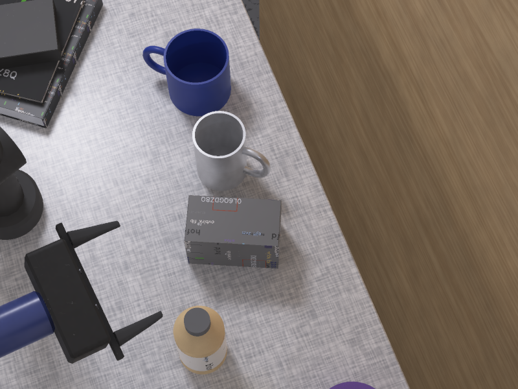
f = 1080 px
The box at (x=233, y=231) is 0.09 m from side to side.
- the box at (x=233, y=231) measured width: 0.09 m
